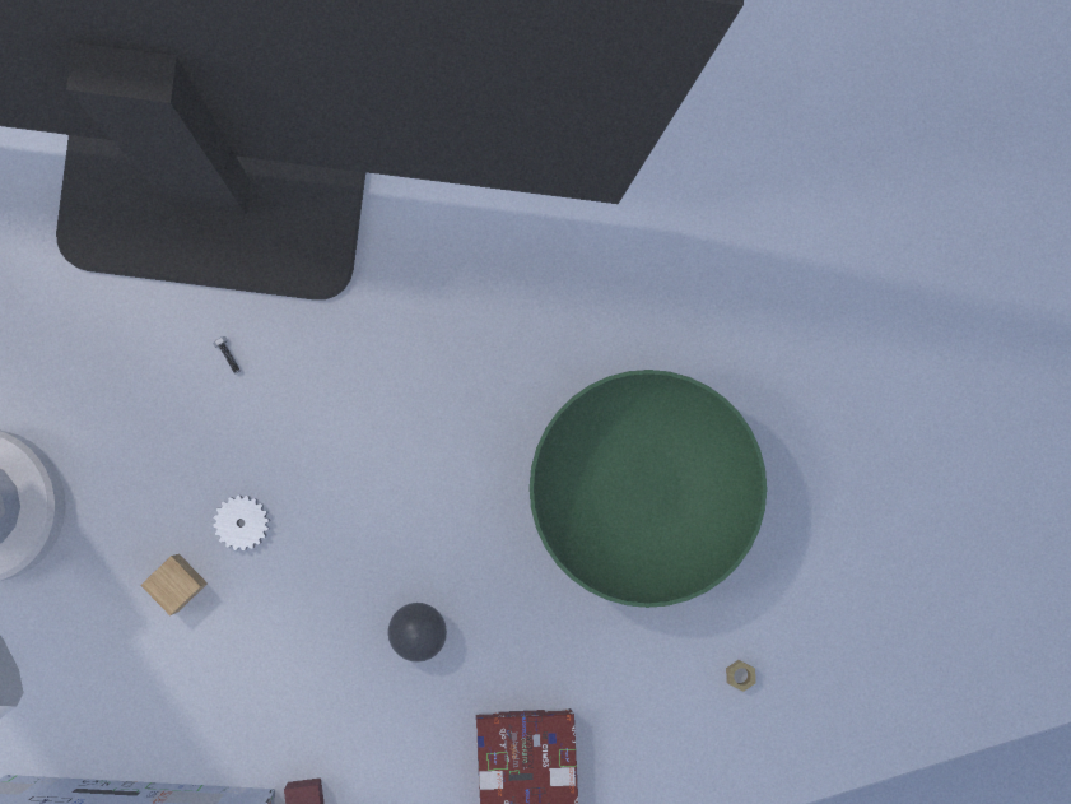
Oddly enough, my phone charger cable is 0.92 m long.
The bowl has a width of 0.165 m.
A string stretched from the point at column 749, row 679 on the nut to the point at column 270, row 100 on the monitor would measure 0.529 m.
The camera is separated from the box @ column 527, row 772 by 0.925 m.
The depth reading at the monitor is 0.737 m.
